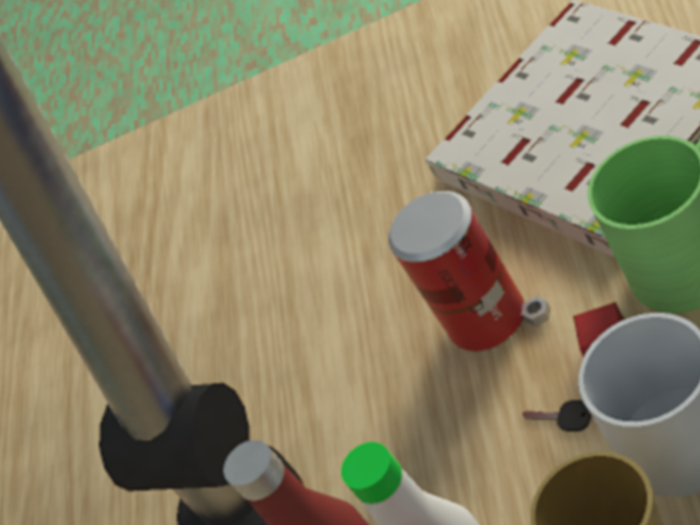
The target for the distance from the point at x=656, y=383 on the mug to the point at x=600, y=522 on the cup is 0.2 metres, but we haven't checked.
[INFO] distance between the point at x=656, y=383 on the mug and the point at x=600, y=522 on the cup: 0.13 metres
